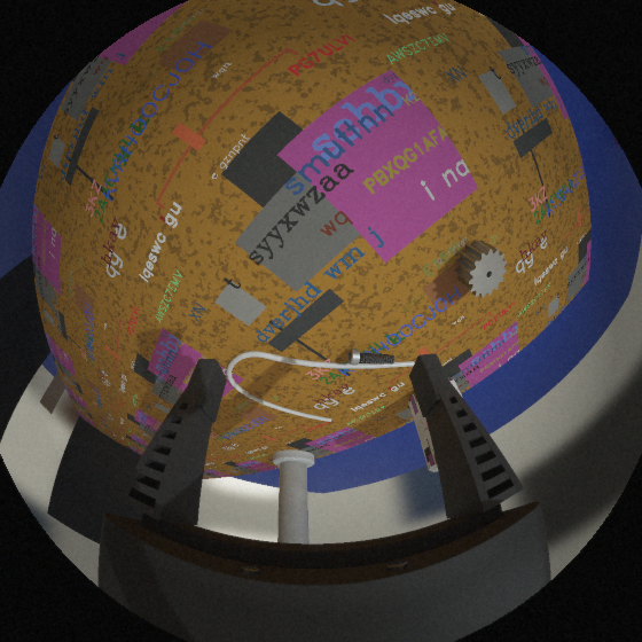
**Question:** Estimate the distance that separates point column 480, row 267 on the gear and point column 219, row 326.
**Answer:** 228 mm.

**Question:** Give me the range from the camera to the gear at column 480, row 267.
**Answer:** 132 mm.

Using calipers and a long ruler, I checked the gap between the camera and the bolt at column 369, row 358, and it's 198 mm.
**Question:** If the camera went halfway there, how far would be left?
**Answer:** 99 mm.

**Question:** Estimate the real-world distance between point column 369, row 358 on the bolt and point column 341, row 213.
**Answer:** 130 mm.

